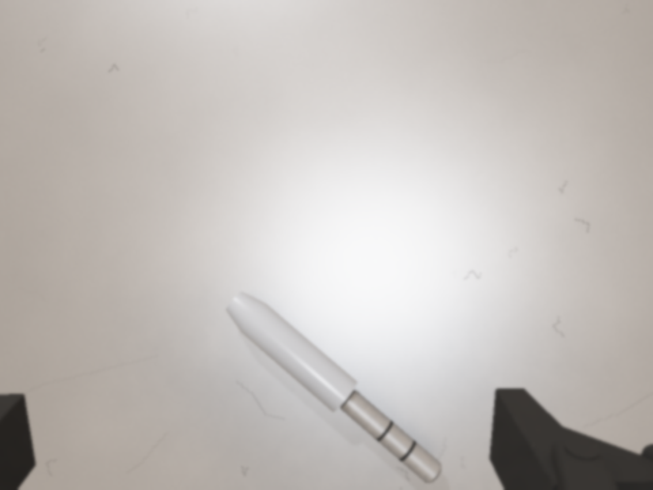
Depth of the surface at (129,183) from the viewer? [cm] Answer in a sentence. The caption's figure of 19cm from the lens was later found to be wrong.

The surface at (129,183) is at a depth of 15.7 cm.

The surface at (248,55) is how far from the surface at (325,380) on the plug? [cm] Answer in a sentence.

As the crow flies, the surface at (325,380) on the plug to the surface at (248,55) is 9 cm.

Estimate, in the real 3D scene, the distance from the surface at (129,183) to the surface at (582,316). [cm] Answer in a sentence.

Going straight from the surface at (129,183) to the surface at (582,316) covers 12.7 cm.

